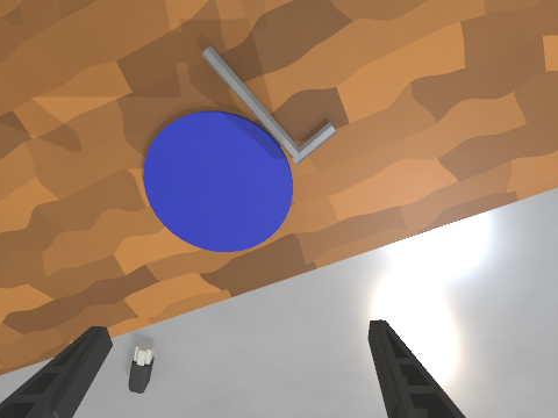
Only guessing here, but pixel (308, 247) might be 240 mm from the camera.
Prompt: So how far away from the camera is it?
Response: 219 mm

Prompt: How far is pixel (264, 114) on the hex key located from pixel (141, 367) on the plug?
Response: 206 mm

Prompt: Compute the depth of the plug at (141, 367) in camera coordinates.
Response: 258 mm

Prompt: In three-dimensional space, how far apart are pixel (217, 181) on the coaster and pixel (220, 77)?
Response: 57 mm

